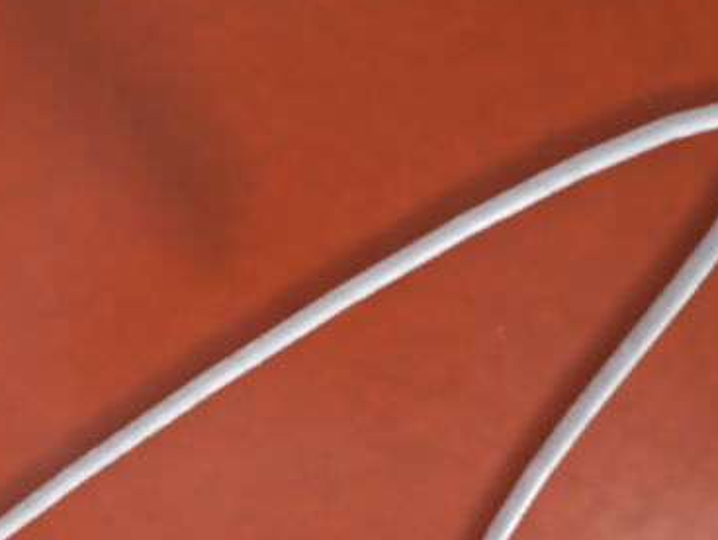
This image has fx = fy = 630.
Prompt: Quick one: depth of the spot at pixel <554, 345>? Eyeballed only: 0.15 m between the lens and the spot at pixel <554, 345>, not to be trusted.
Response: 0.132 m.

